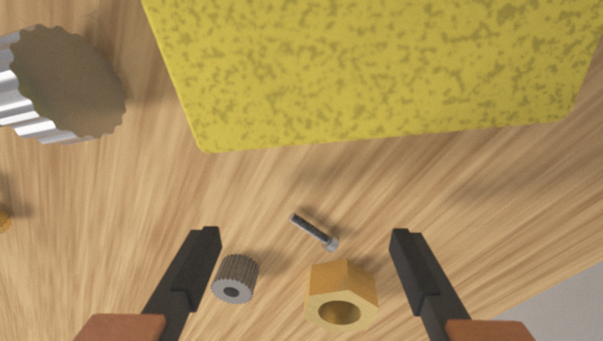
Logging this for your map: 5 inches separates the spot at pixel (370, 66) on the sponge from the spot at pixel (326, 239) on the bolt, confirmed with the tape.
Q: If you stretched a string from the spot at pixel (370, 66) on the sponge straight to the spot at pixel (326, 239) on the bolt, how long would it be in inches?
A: 5 inches.
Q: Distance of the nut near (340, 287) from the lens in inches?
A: About 7 inches.
